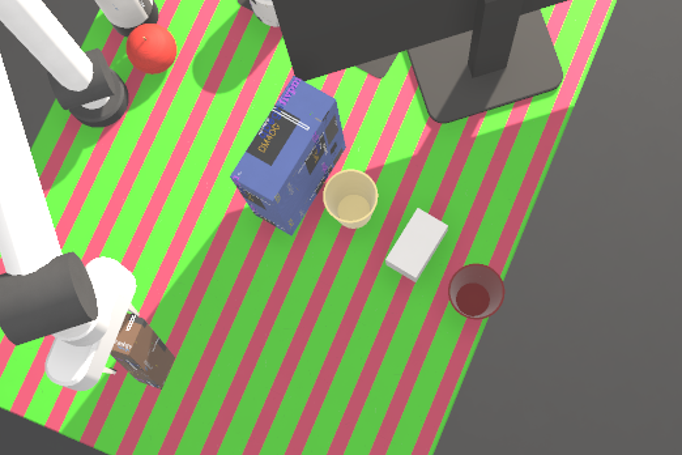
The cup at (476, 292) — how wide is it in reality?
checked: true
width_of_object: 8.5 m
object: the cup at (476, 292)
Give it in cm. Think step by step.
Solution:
8.5 m can't be right, so I'll go by the picture.
Depth ~ 149.2 cm
Opposite edges: (448, 291), (503, 291)
Span in pixels = 503 - 448 = 55 px
Focal length ~ 1020 px
Real span = depth * span in pixels / focal length = 149.2 * 55 / 1020 = 8.0 cm
